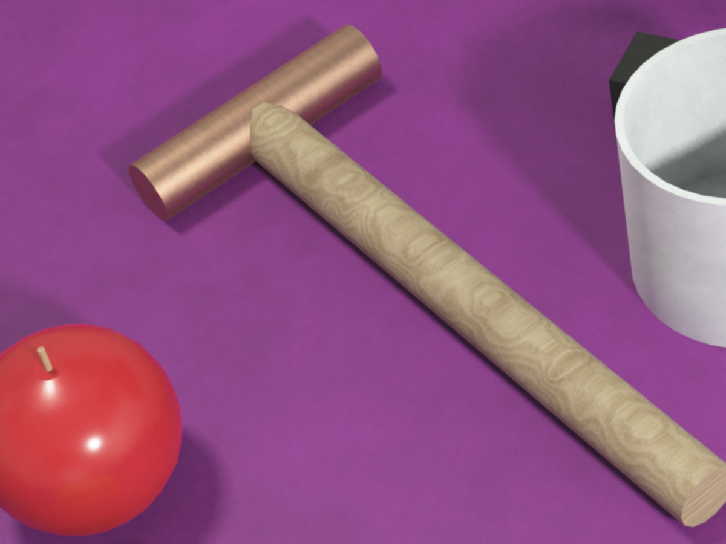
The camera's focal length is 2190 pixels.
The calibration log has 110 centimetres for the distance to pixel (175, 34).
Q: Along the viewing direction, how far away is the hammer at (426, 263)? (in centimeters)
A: about 93.2 centimeters
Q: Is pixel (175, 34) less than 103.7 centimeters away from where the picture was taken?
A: no
